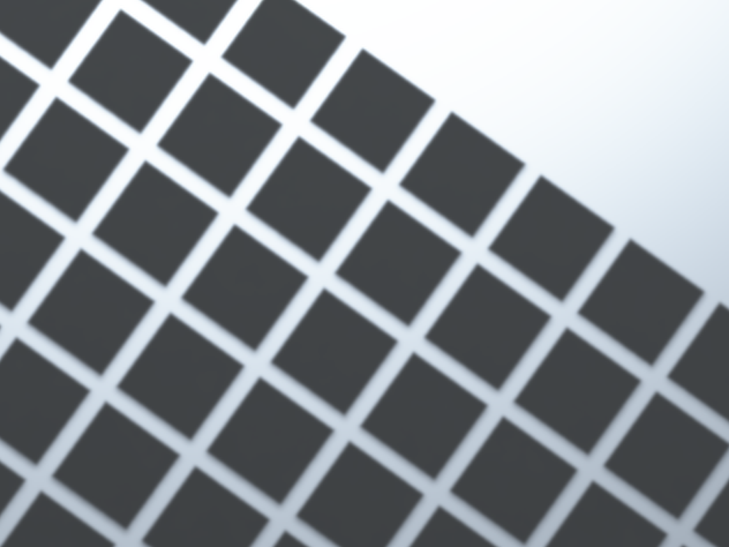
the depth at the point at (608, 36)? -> about 0.981m
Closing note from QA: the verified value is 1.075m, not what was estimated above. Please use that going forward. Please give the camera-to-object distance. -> 1.075m
